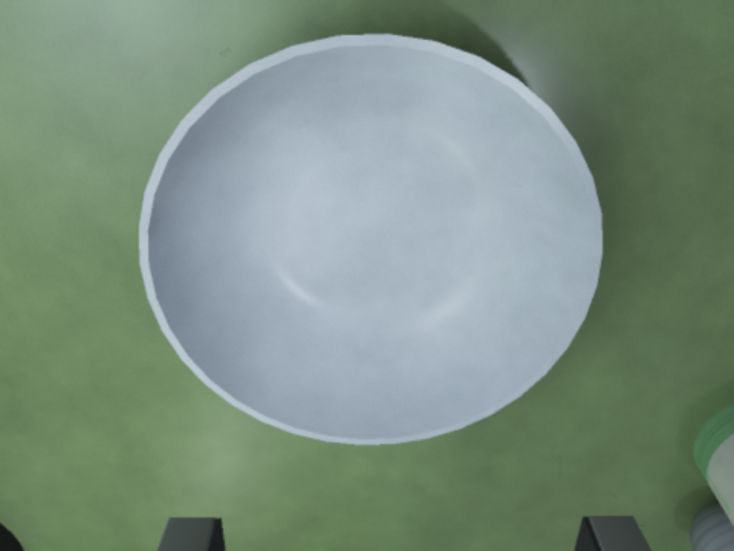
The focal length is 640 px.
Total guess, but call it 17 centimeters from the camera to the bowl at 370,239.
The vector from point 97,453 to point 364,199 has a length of 19 centimeters.
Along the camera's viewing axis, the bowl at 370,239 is 26 centimeters out.
